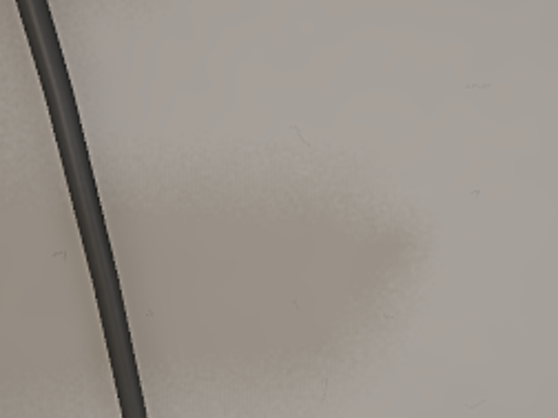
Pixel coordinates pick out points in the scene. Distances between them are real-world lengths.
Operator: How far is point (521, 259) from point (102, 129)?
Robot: 11.4 centimeters
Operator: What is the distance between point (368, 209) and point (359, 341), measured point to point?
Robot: 4 centimeters
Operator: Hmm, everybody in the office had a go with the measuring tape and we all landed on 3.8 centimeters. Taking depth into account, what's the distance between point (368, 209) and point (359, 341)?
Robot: 3.8 centimeters
